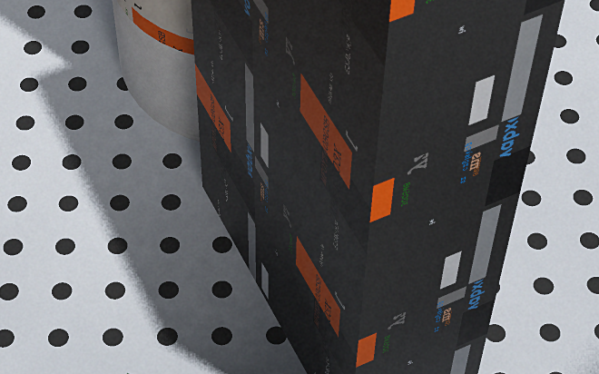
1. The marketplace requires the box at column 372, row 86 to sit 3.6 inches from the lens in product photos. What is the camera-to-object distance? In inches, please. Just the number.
11.1
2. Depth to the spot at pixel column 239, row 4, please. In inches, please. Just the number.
13.5
